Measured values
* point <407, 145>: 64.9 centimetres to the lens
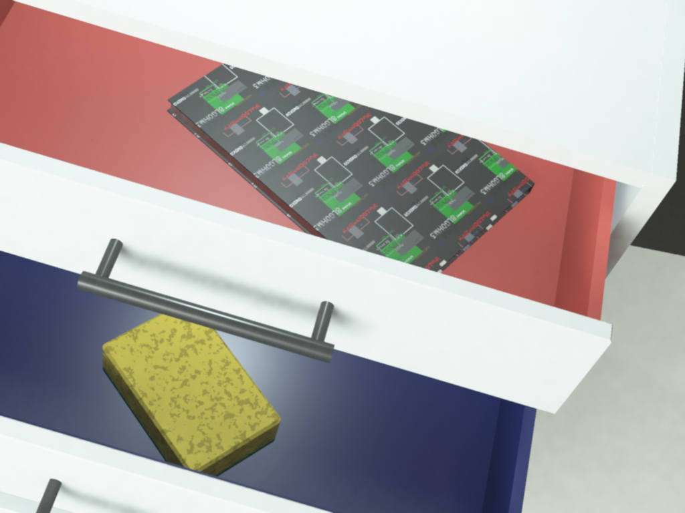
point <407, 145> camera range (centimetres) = 64.9
